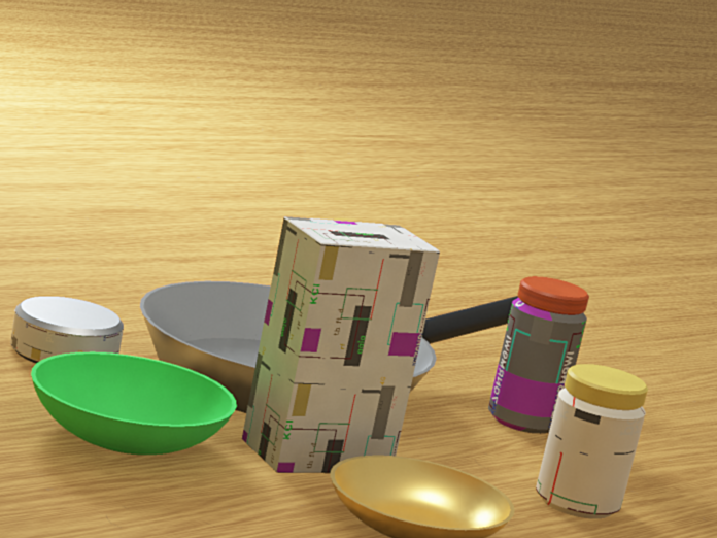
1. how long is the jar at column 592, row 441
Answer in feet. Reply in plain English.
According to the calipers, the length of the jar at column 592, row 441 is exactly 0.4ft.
0.4ft.
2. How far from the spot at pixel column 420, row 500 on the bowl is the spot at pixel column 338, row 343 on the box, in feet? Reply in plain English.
It comes to 0.5ft.
